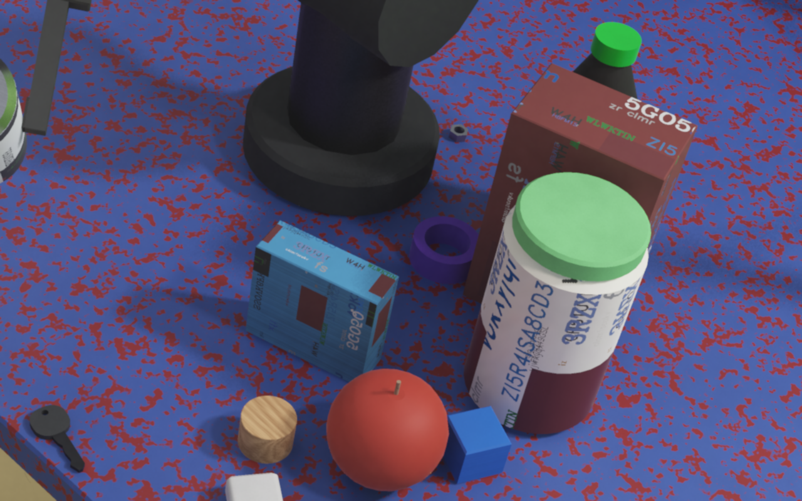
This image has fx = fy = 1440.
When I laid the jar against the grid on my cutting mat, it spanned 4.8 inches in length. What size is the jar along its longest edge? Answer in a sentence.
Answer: The true length of the jar, not its pixel size, is 4.8 inches.
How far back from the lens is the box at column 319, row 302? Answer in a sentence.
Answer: The box at column 319, row 302 is at a depth of 25.4 inches.
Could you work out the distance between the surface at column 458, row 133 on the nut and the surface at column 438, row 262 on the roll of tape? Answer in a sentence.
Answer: Between the surface at column 458, row 133 on the nut and the surface at column 438, row 262 on the roll of tape, the distance is 4.8 inches.
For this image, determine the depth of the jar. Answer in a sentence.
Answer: The camera sees the jar at a depth of 23.7 inches.
